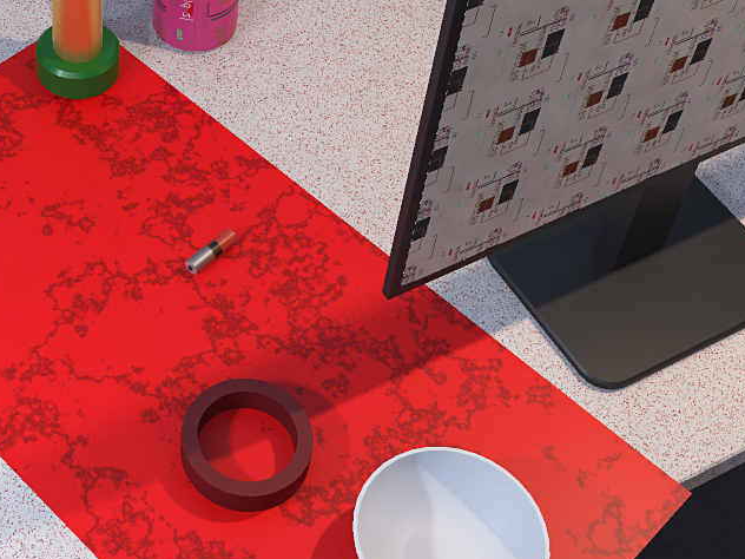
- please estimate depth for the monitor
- About 41.7 inches
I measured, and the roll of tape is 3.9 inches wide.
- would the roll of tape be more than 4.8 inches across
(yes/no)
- No
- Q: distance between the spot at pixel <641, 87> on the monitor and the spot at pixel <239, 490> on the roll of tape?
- About 16.1 inches
